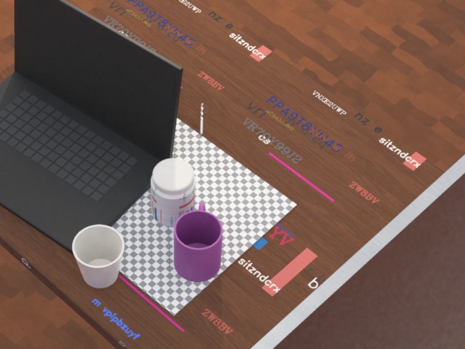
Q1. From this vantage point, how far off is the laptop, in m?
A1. 2.24m.

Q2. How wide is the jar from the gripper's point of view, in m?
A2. 0.07m.

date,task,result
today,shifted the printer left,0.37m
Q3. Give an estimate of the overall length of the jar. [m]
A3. 0.12m.

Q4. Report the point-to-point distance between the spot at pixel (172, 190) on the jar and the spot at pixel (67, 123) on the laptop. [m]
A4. 0.3m.

